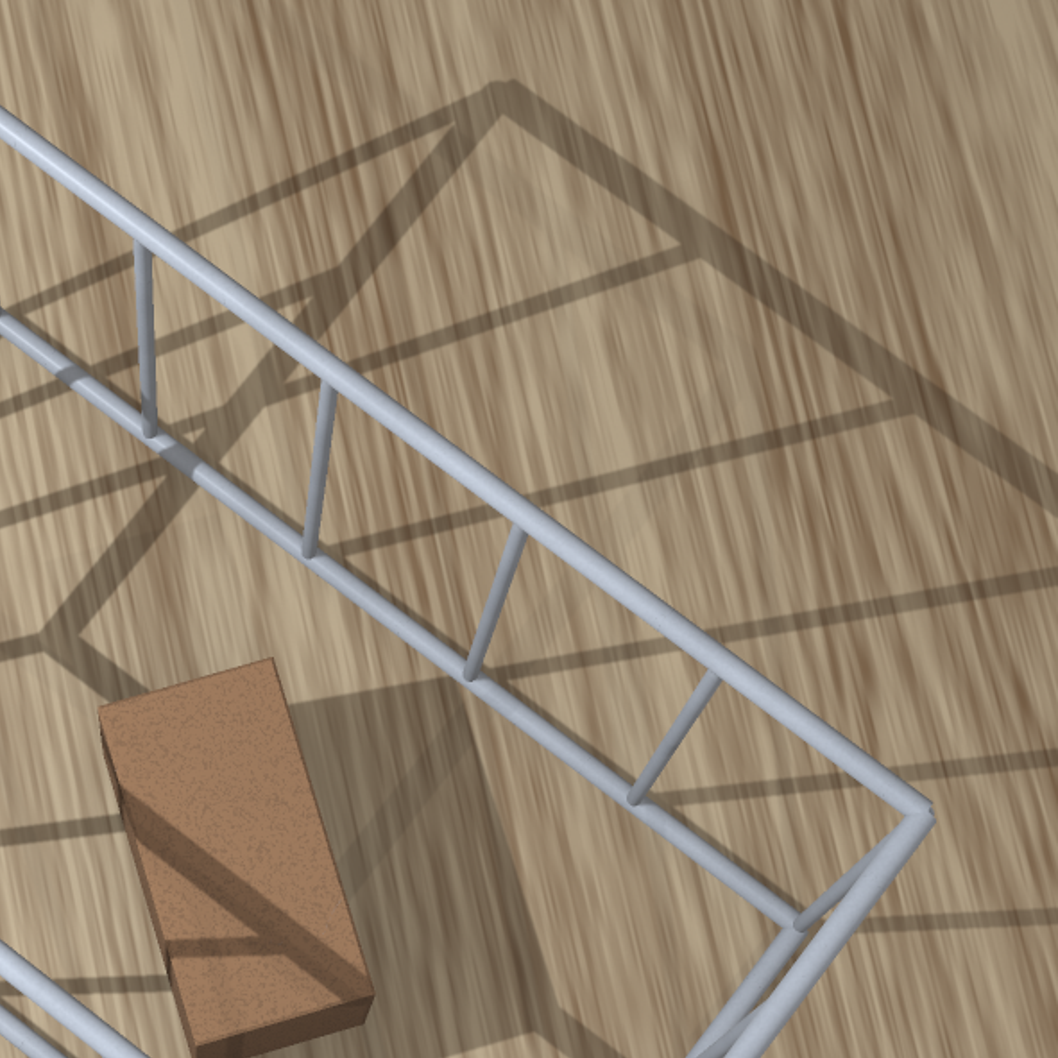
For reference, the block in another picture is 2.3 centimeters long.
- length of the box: 9.3 centimeters
